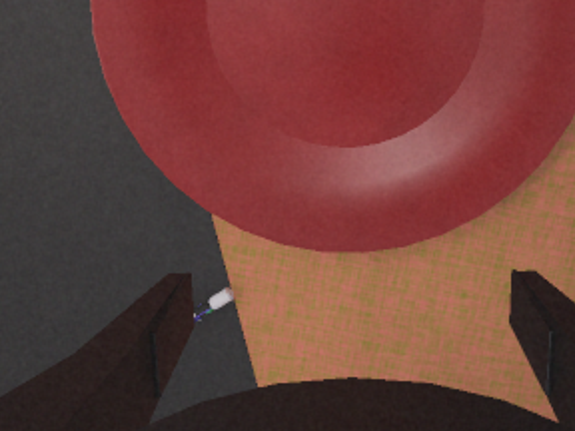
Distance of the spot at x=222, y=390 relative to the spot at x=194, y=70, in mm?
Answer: 204 millimeters
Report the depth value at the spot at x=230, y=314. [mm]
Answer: 376 millimeters
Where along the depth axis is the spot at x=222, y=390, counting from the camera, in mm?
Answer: 396 millimeters
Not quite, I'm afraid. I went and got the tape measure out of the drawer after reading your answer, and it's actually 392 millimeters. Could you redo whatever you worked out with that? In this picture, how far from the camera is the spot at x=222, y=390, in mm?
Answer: 392 millimeters
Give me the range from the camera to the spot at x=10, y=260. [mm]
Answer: 380 millimeters
